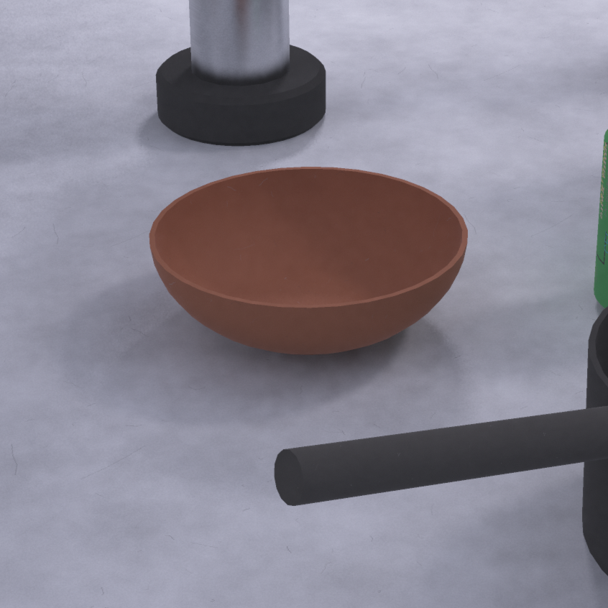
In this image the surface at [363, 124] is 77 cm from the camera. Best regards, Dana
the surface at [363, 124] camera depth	77 cm
